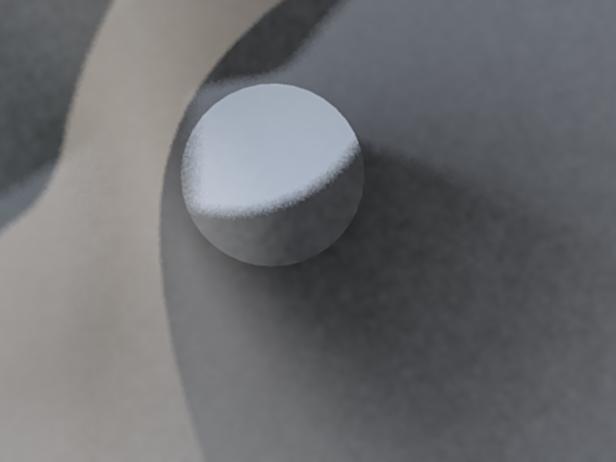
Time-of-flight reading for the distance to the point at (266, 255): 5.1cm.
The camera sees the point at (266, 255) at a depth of 5.1cm.
